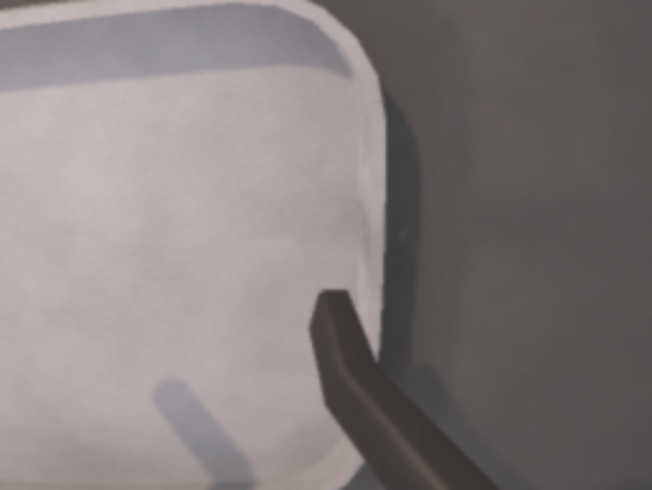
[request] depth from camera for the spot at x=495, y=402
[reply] Around 219 mm.
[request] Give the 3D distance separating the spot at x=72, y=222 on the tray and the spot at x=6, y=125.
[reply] Around 32 mm.
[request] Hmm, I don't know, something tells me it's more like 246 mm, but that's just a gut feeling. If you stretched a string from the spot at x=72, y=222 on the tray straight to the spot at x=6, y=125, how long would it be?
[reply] Around 32 mm.
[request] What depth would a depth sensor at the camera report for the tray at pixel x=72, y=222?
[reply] Around 160 mm.
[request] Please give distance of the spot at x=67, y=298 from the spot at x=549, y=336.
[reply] Around 157 mm.
